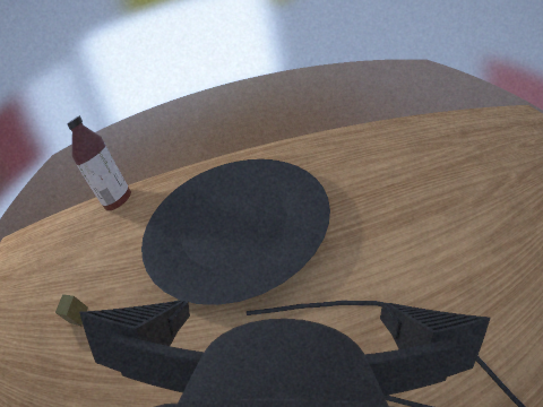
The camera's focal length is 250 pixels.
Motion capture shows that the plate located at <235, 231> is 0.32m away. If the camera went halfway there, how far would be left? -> 0.16m
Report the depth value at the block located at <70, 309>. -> About 0.228m
